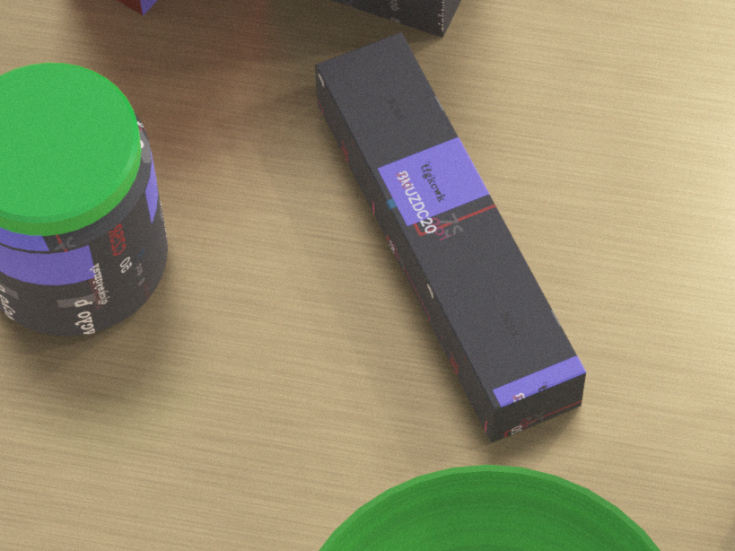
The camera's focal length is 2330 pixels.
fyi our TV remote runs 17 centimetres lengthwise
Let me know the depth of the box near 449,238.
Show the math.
True size ~ 20.3 cm
Opposite edges: (354, 49), (545, 420)
Apparent size = sqrt((545 - 354)**2 + (420 - 49)**2) = 417 px
Depth = focal length * true size / apparent size = 2330 * 20.3 / 417 = 113.4 cm
